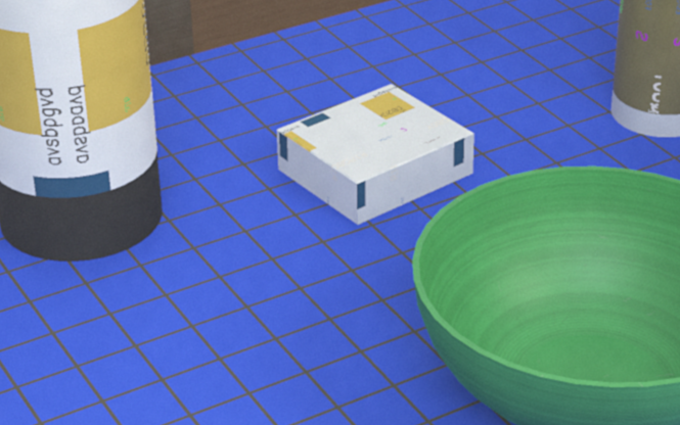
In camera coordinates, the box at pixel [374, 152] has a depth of 36.9 in.
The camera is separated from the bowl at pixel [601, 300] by 33.3 in.
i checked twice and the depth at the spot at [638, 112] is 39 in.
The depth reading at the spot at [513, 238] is 33 in.
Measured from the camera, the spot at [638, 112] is 39 in away.
